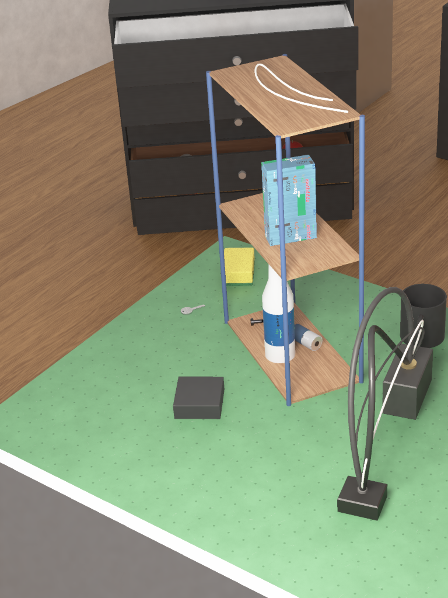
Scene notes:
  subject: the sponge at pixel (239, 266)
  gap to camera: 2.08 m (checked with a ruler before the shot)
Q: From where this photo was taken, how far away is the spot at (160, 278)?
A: 3.12 m
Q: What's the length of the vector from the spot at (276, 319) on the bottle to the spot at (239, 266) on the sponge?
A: 0.27 m
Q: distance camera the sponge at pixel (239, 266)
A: 2.08 m
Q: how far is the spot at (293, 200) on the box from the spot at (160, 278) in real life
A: 1.43 m
